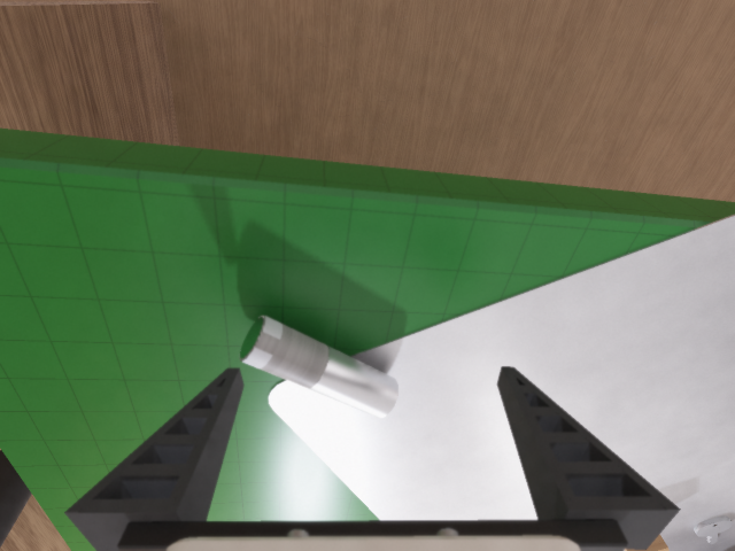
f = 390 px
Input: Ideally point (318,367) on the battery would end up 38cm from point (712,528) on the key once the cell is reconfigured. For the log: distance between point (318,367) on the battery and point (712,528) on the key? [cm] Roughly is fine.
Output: 39cm.
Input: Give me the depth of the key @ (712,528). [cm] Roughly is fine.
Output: 32cm.
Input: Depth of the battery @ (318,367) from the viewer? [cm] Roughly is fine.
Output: 15cm.
